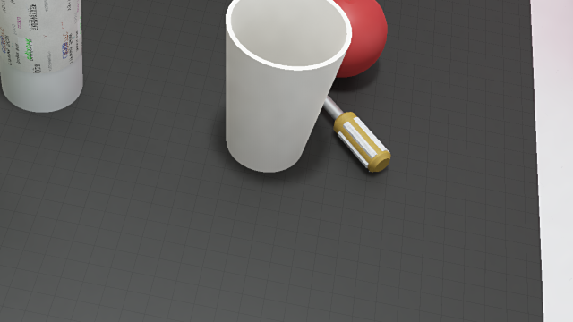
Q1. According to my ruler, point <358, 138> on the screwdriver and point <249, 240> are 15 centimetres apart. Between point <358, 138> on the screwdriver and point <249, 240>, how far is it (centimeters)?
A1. 15

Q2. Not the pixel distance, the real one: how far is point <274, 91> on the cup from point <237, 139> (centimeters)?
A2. 9

